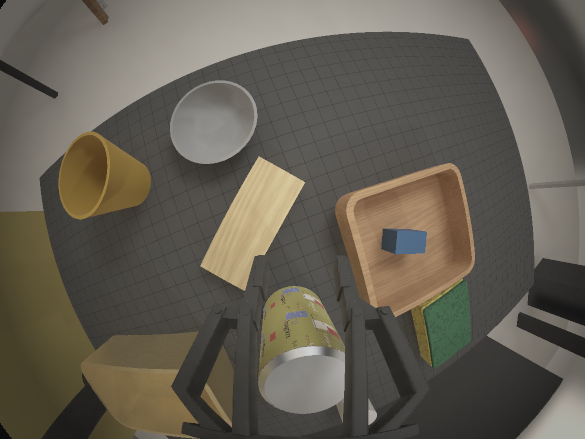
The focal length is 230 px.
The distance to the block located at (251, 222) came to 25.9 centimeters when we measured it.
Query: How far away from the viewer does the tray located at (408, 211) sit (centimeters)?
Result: The depth is 30.5 centimeters.
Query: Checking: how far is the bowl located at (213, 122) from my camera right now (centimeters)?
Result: It's 27.5 centimeters away.
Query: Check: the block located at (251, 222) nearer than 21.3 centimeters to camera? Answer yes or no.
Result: No
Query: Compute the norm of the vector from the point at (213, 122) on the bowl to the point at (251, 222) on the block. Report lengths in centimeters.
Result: I get 14.8 centimeters.
